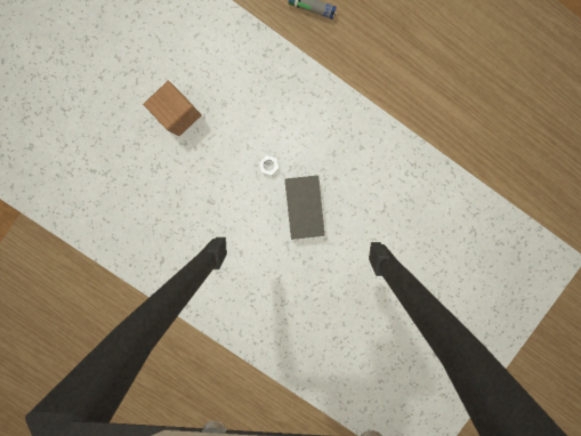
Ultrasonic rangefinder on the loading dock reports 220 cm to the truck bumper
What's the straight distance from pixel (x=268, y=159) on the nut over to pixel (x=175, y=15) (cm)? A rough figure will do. 16
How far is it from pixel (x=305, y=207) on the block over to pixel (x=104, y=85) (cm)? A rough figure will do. 22
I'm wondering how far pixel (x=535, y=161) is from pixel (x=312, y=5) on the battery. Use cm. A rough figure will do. 26
